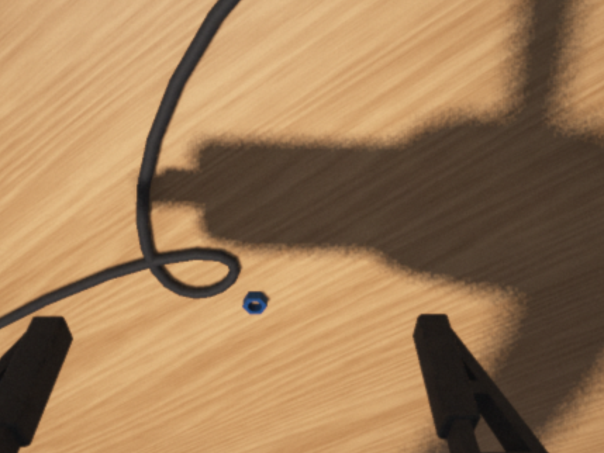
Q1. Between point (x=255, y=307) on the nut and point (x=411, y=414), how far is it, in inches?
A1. 4.9 inches

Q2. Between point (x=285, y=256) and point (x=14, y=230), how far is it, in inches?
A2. 4.3 inches

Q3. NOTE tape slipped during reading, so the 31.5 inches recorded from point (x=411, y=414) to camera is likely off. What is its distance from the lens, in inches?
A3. 11.1 inches

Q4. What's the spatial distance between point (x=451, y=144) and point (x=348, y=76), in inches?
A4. 1.8 inches

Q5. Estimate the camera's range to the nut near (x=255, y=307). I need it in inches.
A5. 8.9 inches

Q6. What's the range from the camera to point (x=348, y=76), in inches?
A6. 6.5 inches

